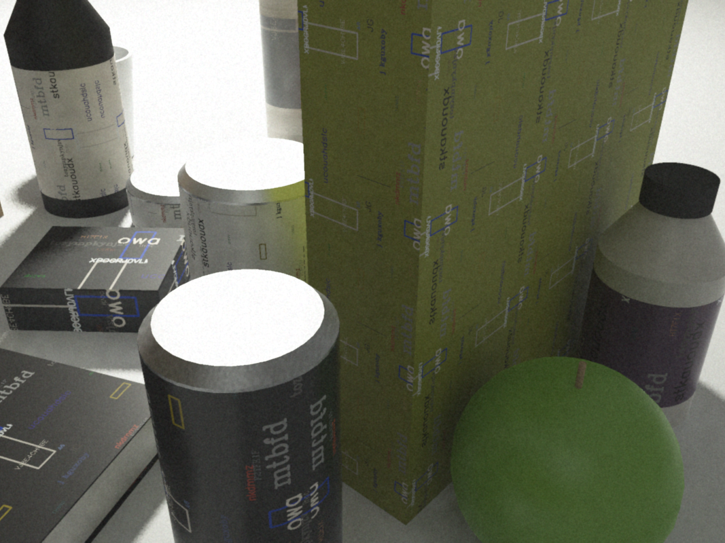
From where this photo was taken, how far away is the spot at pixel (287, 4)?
23.2 inches
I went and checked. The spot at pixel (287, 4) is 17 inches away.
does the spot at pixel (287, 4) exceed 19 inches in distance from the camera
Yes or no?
no
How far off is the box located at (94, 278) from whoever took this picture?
11.9 inches
